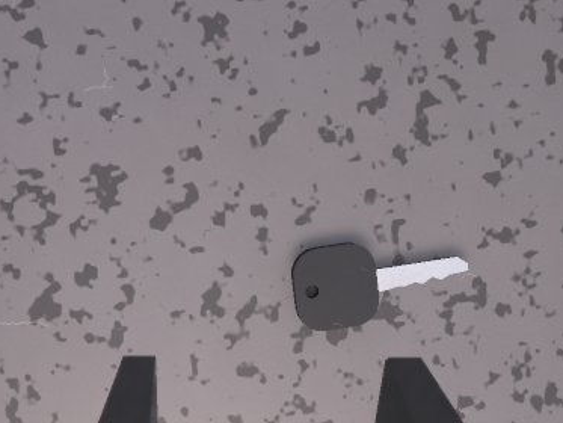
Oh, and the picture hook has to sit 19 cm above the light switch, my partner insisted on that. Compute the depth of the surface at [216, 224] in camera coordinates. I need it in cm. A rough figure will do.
22
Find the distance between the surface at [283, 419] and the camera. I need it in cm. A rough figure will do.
23
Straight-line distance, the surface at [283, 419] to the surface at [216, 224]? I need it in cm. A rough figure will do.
6
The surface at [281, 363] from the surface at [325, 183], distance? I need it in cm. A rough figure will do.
5
